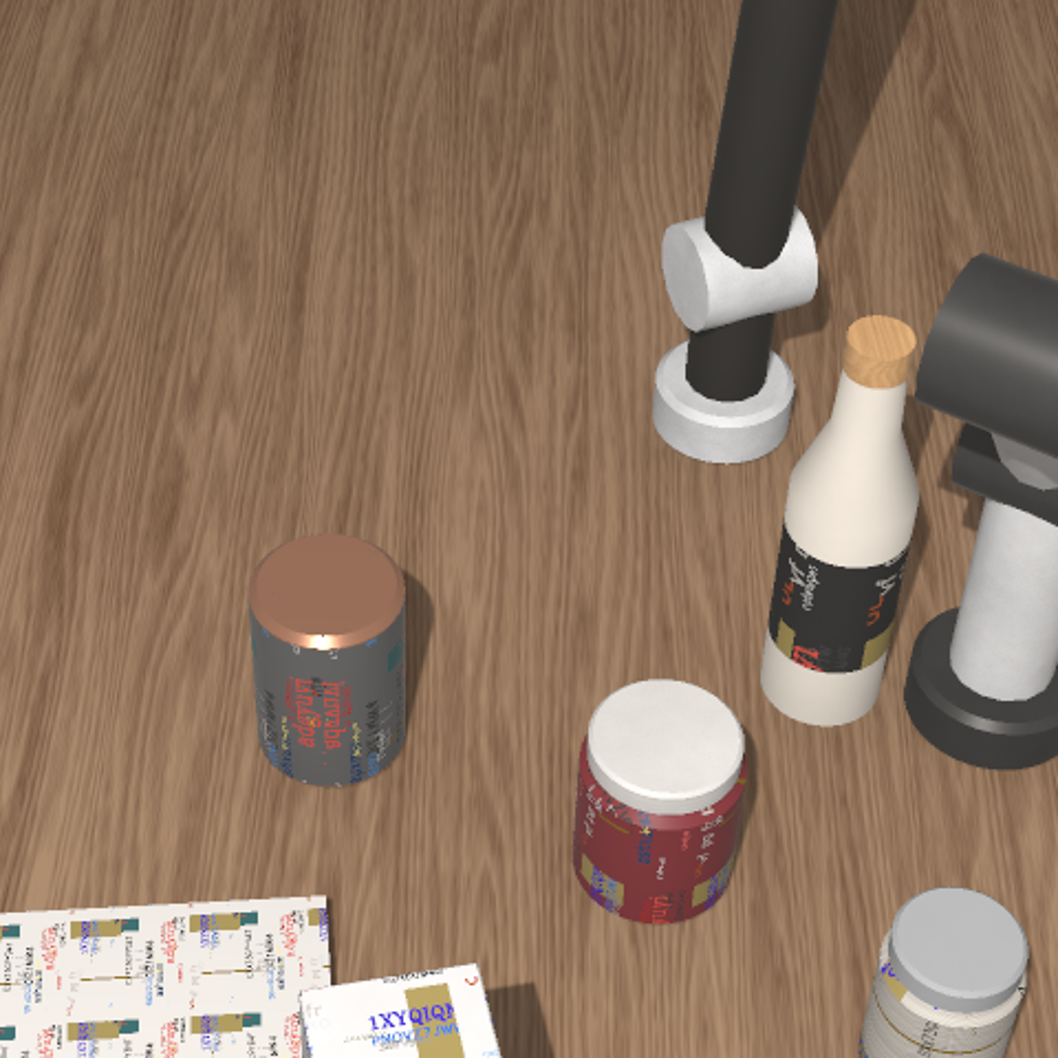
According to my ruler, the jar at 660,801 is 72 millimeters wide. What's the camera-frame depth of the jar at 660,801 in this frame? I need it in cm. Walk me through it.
Physical size = 7.2 cm (from the question)
Edge pixels: (579, 790), (738, 813)
Apparent size = sqrt((738 - 579)^2 + (813 - 790)^2) = 161 px
Focal length: about 2460 px
Distance from the camera = focal length * physical size / apparent size = 2460 * 7.2 / 161 = 110.0 cm
